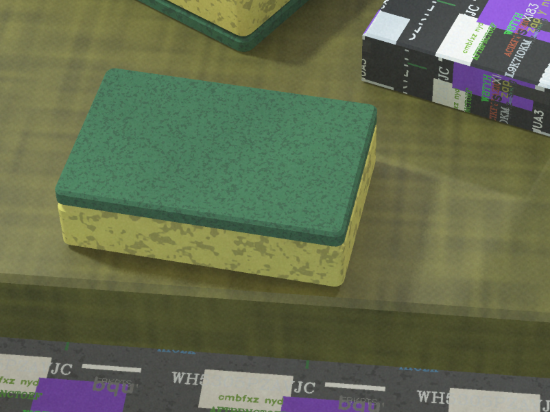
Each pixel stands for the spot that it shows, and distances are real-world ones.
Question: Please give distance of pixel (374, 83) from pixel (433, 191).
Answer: about 0.051 meters

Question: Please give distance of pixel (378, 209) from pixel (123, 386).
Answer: about 0.881 meters

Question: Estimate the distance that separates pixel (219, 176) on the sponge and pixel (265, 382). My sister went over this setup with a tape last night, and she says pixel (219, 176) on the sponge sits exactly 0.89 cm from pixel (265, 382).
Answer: It looks closer to 0.89 meters, so I'd double-check that 0.89 cm.

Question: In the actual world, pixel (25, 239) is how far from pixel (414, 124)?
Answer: about 0.129 meters

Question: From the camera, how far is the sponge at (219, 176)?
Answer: about 0.491 meters

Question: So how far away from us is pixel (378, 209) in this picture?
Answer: about 0.514 meters

